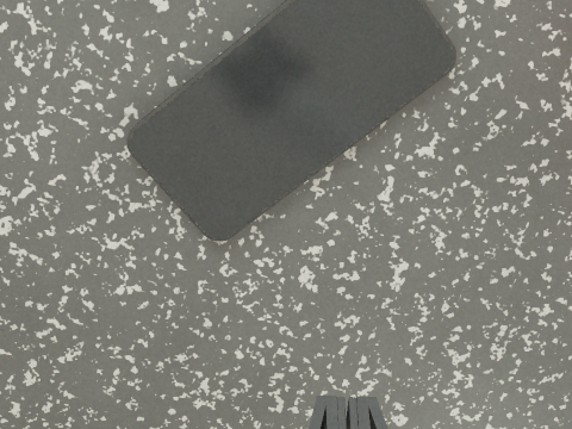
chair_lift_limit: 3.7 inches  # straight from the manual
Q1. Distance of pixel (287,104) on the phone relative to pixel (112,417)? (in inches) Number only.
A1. 8

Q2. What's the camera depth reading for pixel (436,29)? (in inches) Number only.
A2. 13

